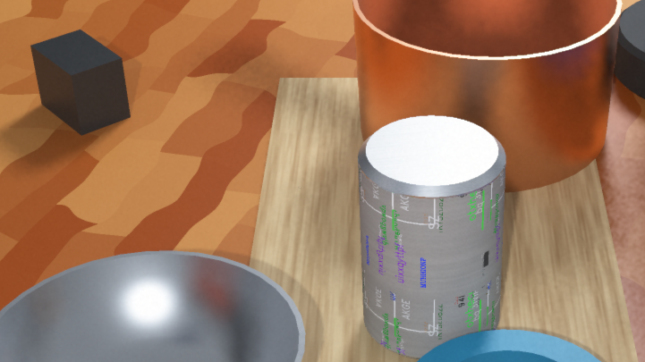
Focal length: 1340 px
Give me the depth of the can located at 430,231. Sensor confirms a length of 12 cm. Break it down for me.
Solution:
Actual size = 12.0 cm (from the question)
Opposite edges: (432, 116), (432, 349)
Size in the image = 349 - 116 = 233 px
Distance = focal length · actual size / size in the image = 1340 · 12.0 / 233 = 69.0 cm
